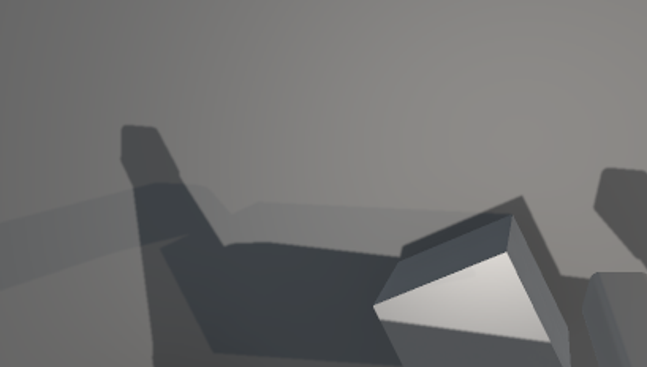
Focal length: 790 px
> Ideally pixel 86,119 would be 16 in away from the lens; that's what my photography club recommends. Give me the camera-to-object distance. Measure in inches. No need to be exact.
8 in
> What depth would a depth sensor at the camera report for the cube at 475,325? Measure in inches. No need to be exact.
6 in
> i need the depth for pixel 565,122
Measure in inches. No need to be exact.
7 in
